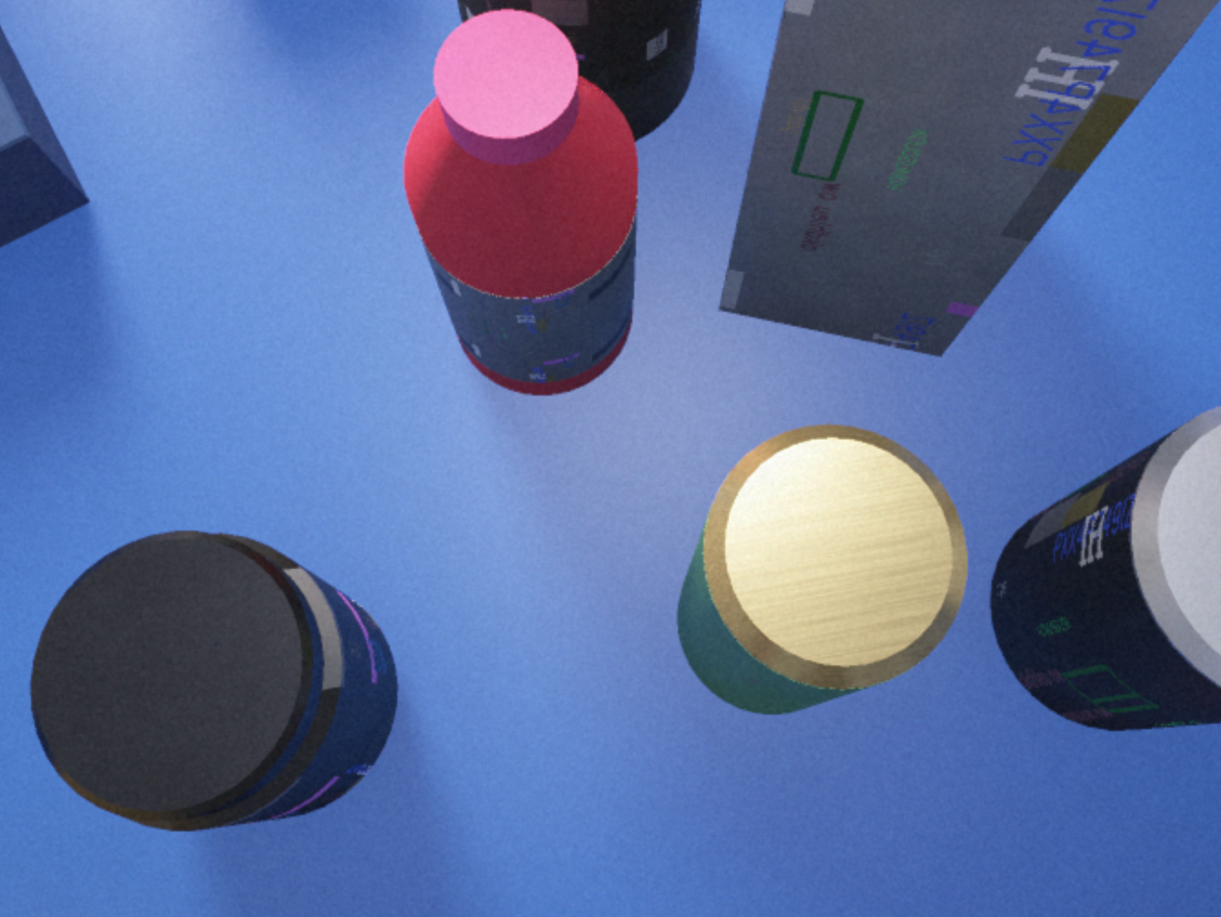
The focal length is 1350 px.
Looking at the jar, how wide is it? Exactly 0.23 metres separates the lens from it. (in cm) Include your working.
Depth ≈ 23.0 cm (as stated)
Edges: (214, 533), (214, 826)
Apparent span = 826 − 533 = 293 px
Actual span = depth × apparent span ÷ focal length = 23.0 × 293 ÷ 1350 = 5.0 cm
